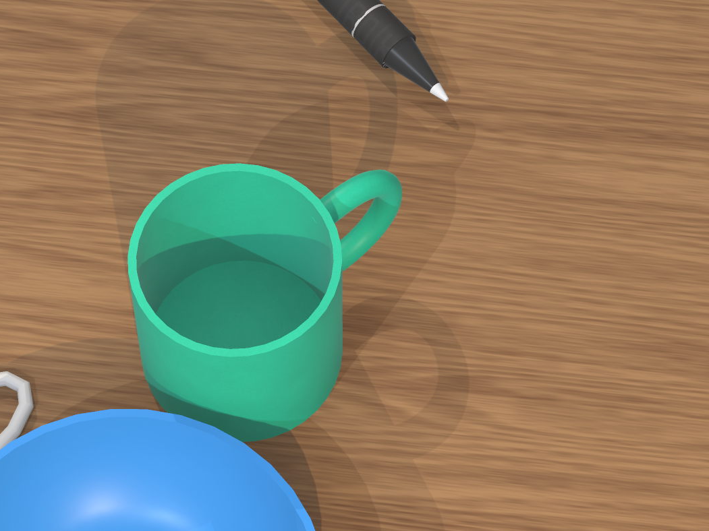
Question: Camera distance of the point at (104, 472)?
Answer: I'd estimate 1135 mm.

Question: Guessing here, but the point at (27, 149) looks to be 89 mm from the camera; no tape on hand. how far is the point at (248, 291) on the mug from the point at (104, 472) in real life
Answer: Estimated: 94 mm.

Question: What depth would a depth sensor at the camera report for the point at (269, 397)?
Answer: The depth is 1126 mm.

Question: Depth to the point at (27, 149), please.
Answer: It's 1211 mm away.

